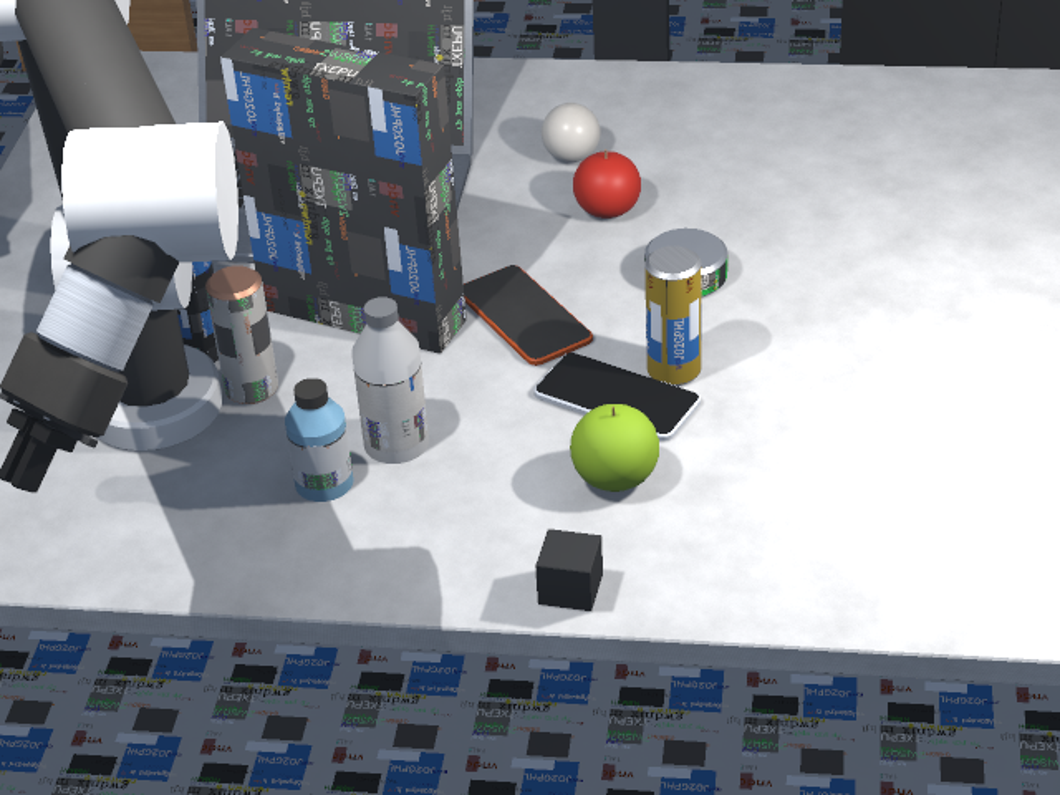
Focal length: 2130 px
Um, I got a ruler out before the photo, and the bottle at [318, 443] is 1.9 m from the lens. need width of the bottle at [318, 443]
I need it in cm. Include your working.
Distance = 190.0 cm, as given
Edge pixels: (288, 444), (347, 435)
Span in the image = √((347 - 288)² + (444 - 435)²) = 60 px
Physical span = distance · span in the image / focal length = 190.0 · 60 / 2130 = 5.4 cm
